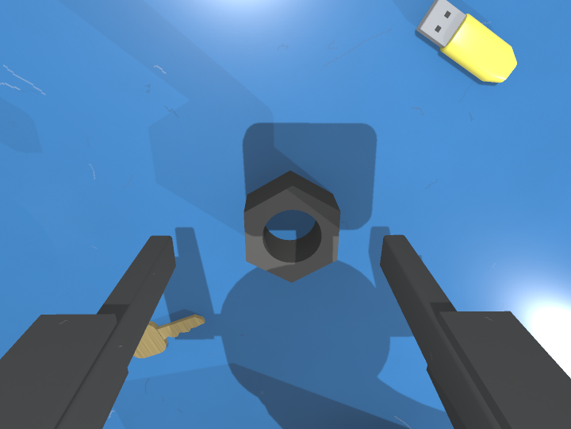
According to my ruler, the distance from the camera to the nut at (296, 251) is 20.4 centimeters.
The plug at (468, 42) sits 16.7 centimeters from the camera.
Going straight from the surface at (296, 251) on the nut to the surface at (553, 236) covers 15.9 centimeters.
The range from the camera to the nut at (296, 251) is 20.4 centimeters.
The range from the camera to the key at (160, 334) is 23.8 centimeters.
